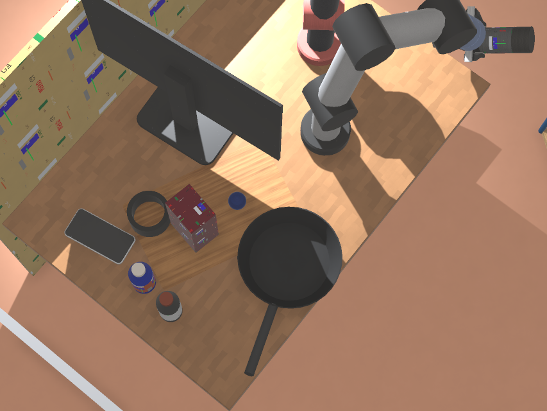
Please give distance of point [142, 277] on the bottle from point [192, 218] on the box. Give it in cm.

17

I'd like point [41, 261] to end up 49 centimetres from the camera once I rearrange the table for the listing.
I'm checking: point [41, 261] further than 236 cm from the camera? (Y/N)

Y

